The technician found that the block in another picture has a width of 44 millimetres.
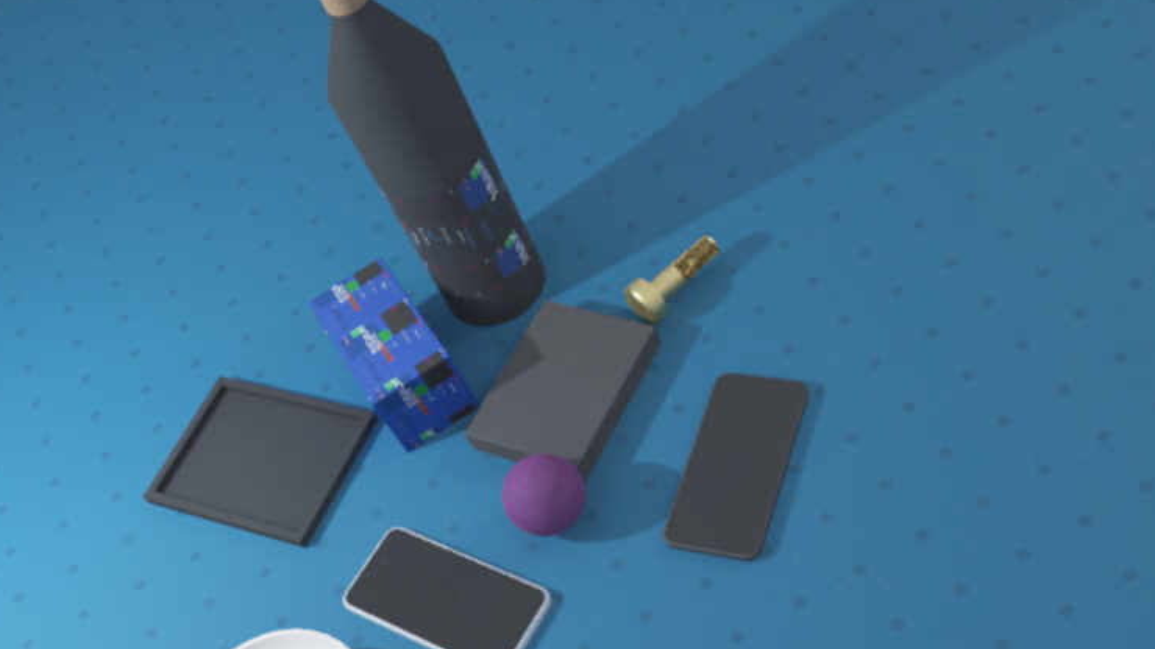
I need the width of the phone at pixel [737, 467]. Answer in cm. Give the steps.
Depth ≈ 94.2 cm
Opposite edges: (689, 451), (782, 479)
Size in the image = √((782 − 689)² + (479 − 451)²) = 97 px
Focal length ≈ 1290 px
True size = depth × size in the image ÷ focal length = 94.2 × 97 ÷ 1290 = 7.1 cm
